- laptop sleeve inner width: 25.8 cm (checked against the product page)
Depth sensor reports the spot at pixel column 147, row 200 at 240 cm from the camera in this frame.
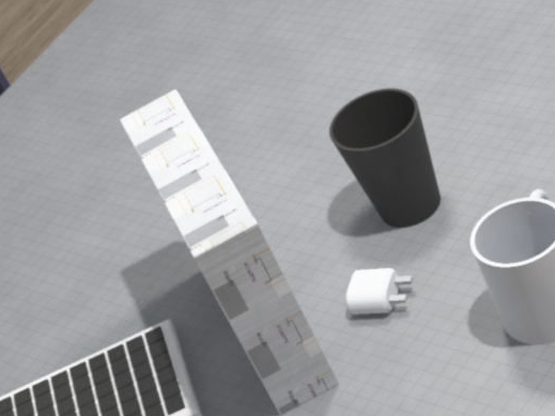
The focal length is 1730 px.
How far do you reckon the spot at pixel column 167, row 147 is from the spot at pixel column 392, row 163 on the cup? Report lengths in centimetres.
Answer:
28 centimetres
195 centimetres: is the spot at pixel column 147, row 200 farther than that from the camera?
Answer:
yes
